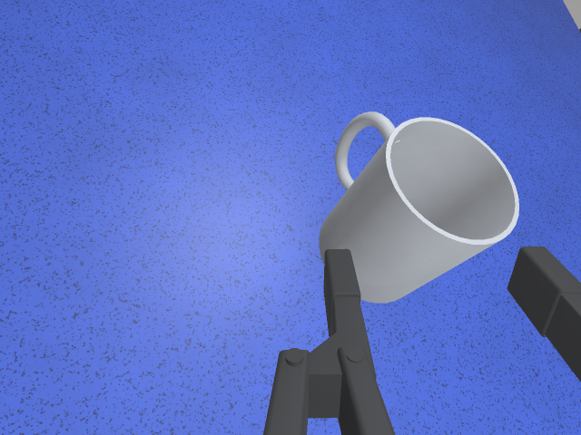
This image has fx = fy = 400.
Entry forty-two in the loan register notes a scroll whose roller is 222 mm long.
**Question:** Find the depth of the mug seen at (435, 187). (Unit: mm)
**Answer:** 309

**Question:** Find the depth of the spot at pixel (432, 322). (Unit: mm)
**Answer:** 321

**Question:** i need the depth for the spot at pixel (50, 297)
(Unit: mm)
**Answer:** 250

